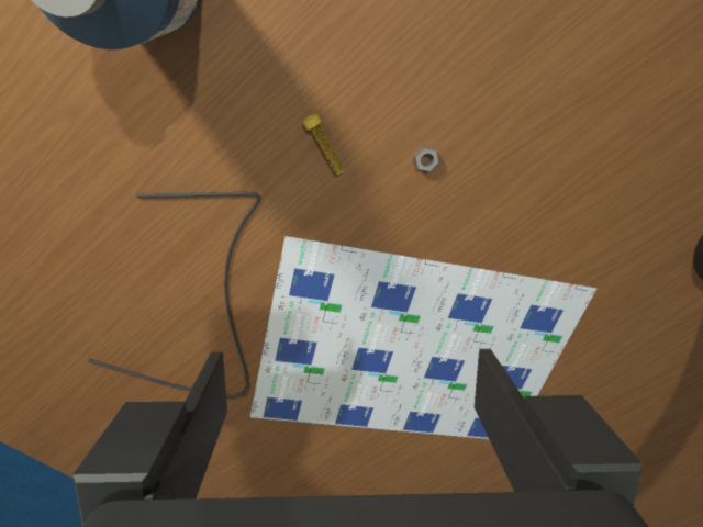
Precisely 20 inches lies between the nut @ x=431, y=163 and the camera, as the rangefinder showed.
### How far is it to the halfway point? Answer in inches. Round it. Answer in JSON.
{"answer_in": 10}

